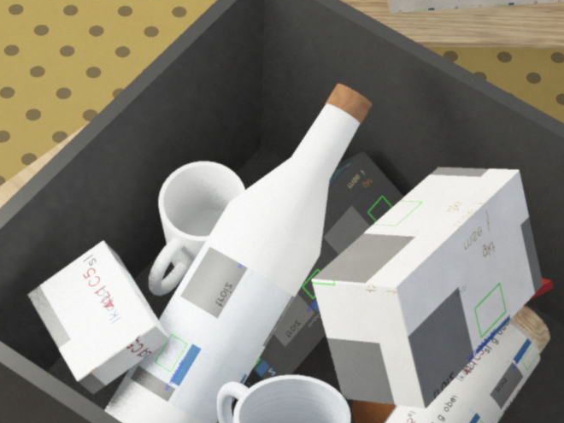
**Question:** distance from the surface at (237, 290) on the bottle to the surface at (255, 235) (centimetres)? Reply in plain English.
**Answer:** Close to 4 cm.

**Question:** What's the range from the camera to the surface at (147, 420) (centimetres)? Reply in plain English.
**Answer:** Looks like 134 cm.

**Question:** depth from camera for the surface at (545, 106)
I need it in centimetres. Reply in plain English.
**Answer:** 289 cm.

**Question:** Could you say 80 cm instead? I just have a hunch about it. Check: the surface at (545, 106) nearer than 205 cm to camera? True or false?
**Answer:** false

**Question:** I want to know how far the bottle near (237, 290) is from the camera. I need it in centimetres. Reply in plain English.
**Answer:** It's about 134 cm away.

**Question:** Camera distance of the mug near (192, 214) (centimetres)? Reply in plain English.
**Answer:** Depth: 151 cm.

